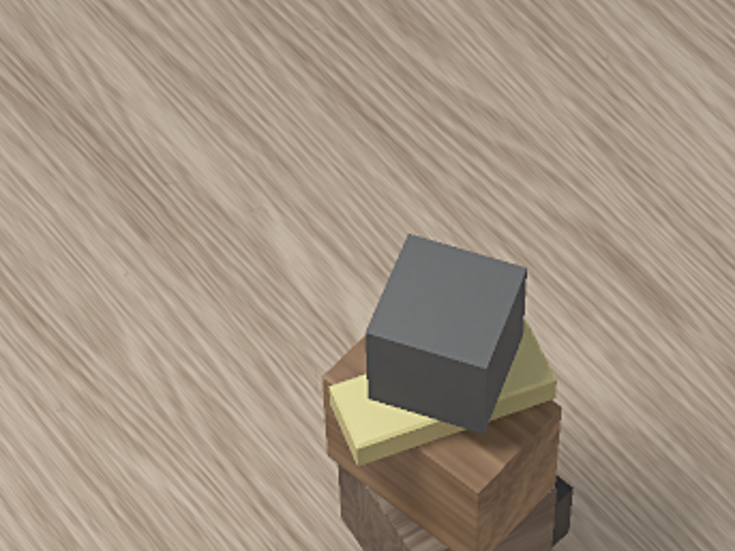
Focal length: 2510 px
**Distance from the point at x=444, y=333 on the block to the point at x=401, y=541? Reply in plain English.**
Roughly 0.101 m.

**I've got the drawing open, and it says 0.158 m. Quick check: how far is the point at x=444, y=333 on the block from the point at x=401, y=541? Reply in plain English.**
The answer is 0.158 m.

